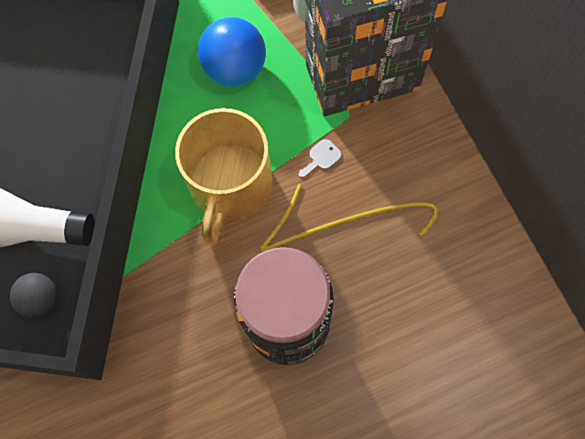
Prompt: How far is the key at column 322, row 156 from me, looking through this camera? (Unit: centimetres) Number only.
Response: 68.6

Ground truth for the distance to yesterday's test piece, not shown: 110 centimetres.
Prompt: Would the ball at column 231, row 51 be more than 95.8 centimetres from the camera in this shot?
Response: No

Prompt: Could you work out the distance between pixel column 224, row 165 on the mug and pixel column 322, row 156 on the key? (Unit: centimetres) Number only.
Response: 9.7

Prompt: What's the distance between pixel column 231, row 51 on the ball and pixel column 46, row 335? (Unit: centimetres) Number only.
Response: 31.3

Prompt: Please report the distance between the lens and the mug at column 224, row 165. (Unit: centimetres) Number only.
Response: 68.4

